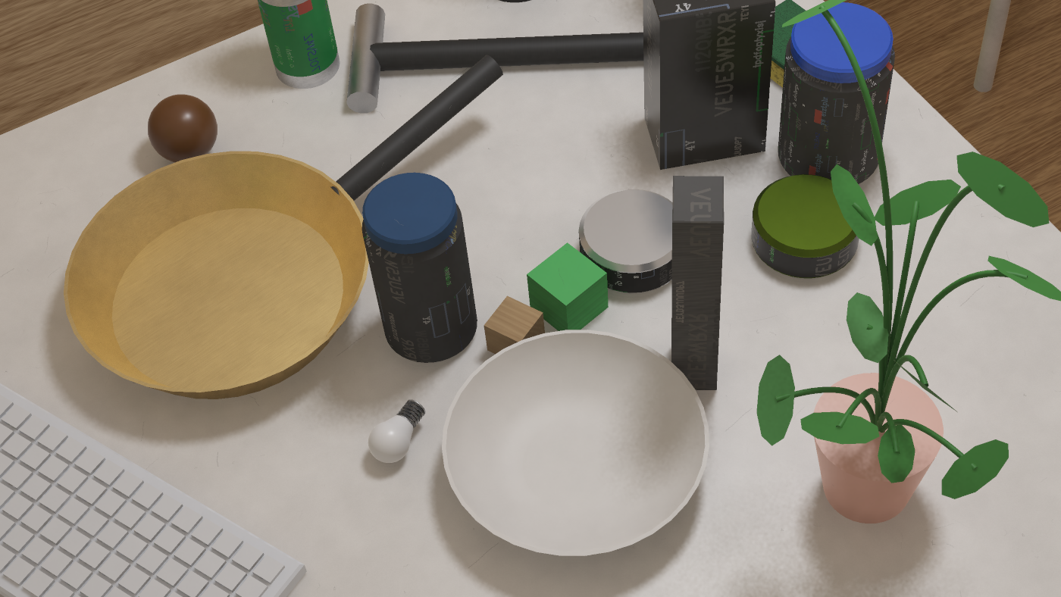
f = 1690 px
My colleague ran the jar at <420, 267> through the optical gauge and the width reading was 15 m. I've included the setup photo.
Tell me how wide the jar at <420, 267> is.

About 0.071 m, going by the photo. Is 15 m a typo?

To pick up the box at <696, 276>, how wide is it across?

0.033 m

